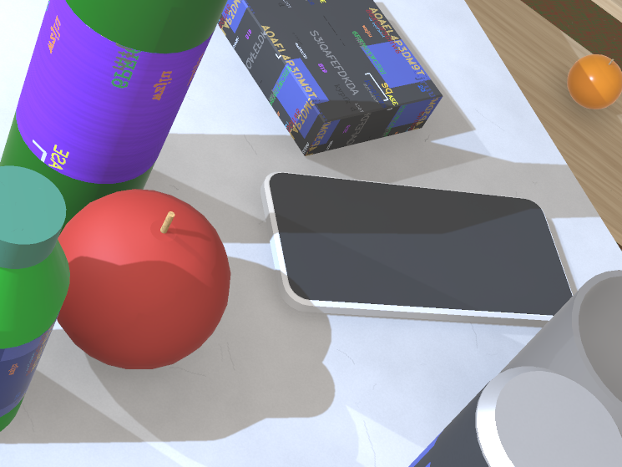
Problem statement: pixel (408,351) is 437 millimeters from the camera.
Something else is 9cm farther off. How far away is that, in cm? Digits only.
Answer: 52.7
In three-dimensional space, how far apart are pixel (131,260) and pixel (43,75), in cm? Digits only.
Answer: 6.1
